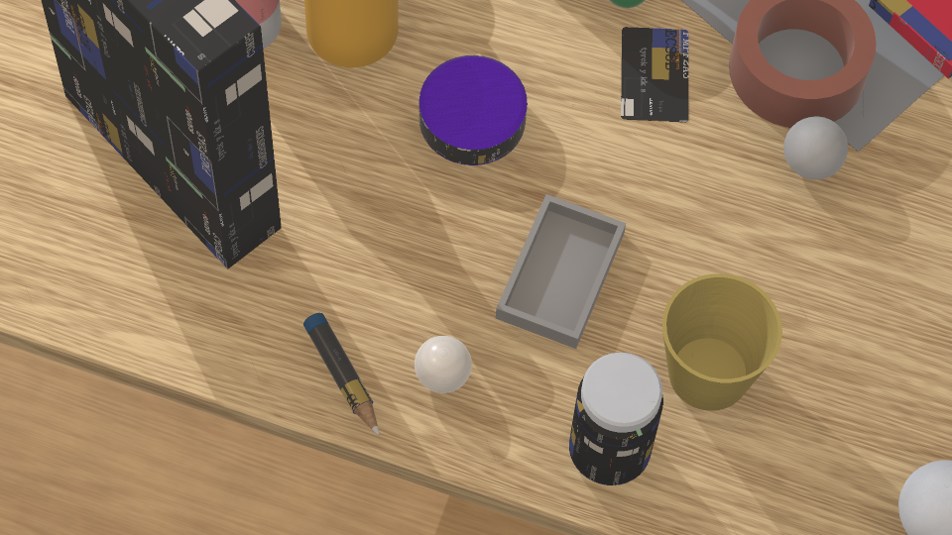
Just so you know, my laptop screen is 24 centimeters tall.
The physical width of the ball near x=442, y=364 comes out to 4 centimeters.
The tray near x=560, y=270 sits 183 centimeters from the camera.
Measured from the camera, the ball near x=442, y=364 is 175 centimeters away.
